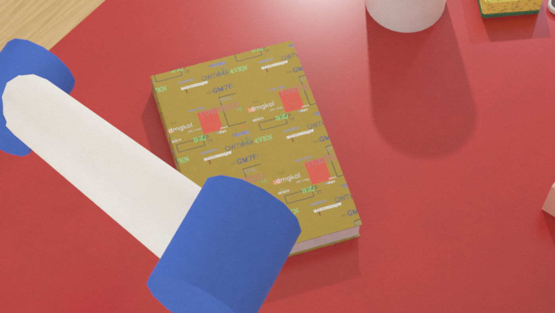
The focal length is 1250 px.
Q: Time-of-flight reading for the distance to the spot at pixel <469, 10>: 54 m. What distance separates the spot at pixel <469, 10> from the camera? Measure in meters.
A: 54 m can't be right. It looks like about 1.292 m.
